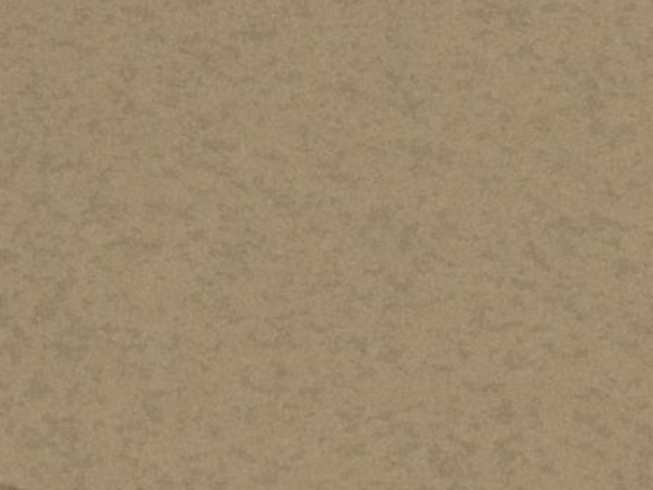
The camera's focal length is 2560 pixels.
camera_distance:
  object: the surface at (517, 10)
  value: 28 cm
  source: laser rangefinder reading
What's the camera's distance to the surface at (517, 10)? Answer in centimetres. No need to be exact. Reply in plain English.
You said it's 28 cm.
